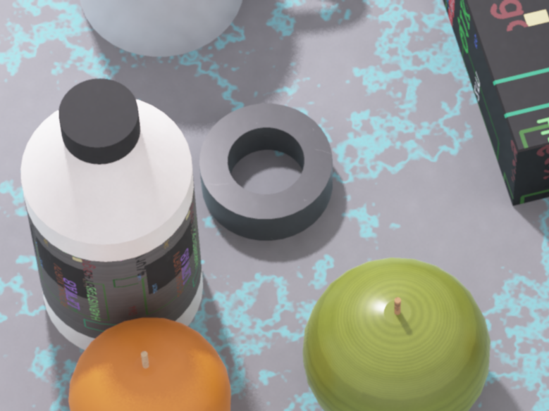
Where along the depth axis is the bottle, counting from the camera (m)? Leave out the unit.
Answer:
1.24
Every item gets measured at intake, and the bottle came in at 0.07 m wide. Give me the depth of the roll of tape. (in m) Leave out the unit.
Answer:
1.47
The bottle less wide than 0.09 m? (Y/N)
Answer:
Y
